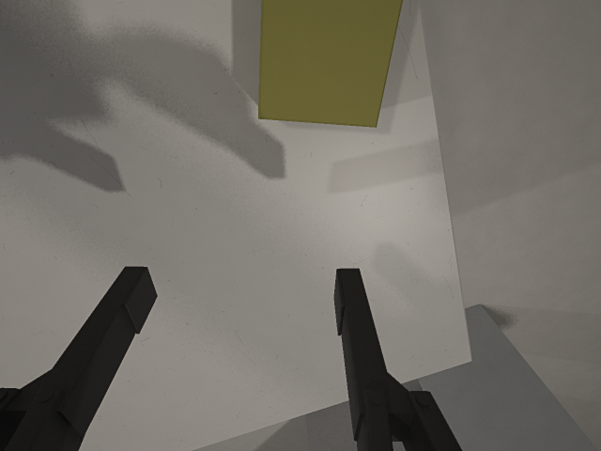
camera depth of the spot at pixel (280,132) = 19.6 cm
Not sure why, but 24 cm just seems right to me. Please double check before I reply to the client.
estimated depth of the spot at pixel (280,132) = 19.6 cm
